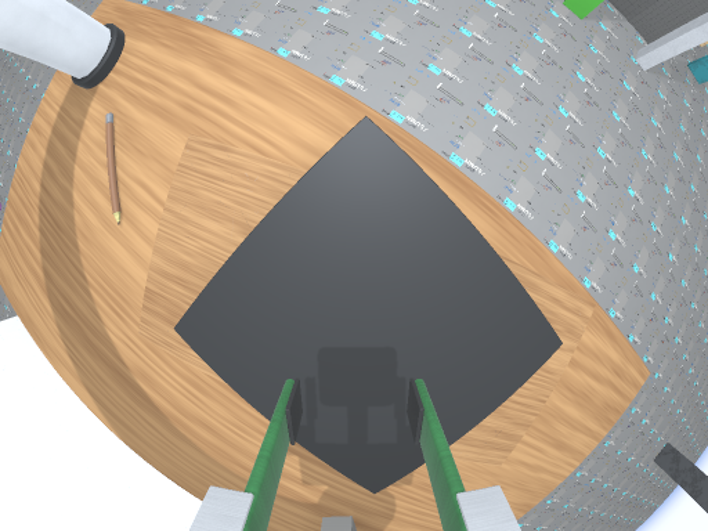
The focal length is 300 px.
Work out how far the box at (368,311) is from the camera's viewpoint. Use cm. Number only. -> 21.2
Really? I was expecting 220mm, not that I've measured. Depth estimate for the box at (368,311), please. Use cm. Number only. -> 21.2
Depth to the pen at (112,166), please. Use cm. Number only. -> 23.4
